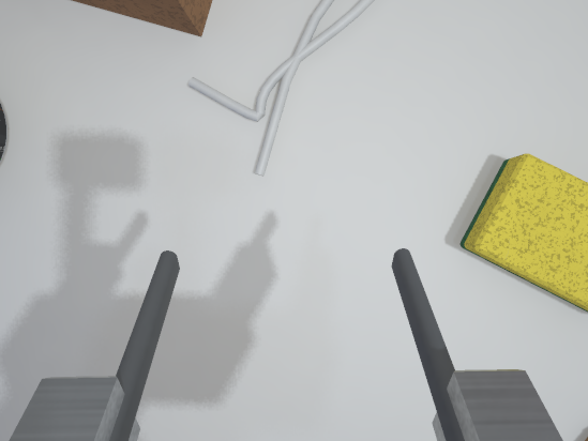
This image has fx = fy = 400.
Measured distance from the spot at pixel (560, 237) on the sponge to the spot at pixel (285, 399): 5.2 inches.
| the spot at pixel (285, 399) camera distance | 7 inches. |
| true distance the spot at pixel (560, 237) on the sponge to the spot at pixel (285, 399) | 5.2 inches. |
